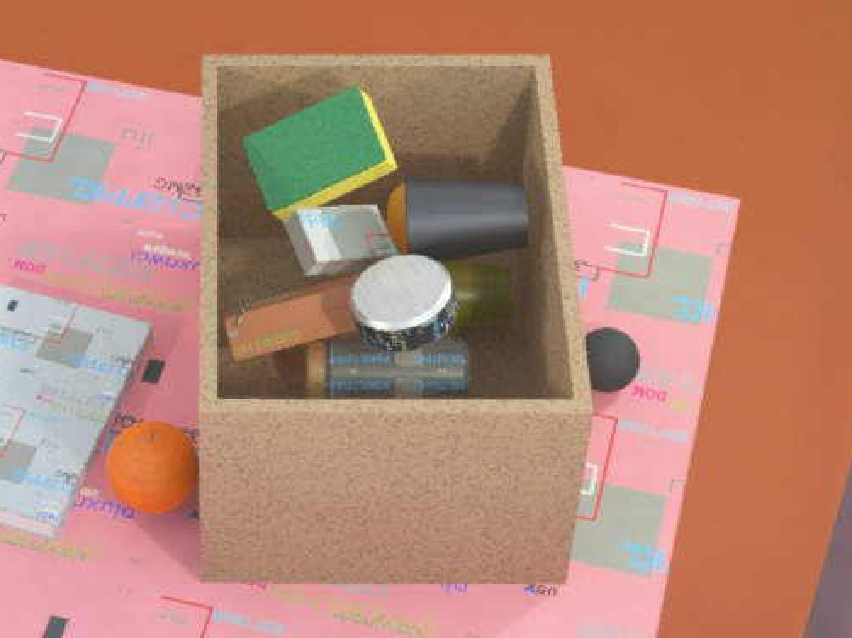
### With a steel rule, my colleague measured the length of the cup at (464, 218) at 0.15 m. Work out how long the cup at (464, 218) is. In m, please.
0.15 m

